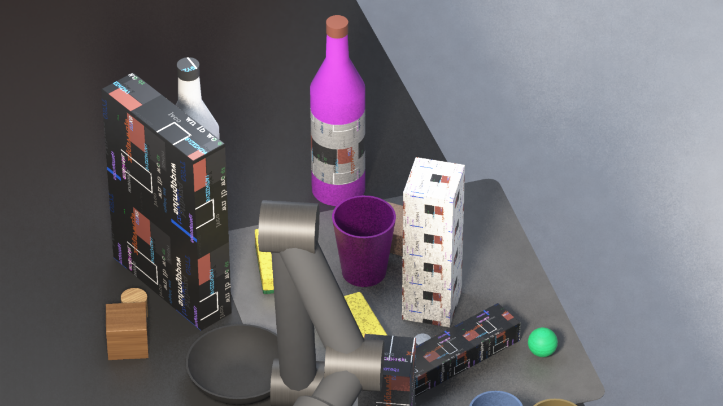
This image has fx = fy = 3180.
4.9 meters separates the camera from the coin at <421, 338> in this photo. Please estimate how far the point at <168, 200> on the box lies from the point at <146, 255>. Roughly 0.17 meters.
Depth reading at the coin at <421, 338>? 4.9 meters.
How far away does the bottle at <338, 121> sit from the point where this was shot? Roughly 5.02 meters.
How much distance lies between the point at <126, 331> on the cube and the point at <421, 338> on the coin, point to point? Roughly 0.45 meters.
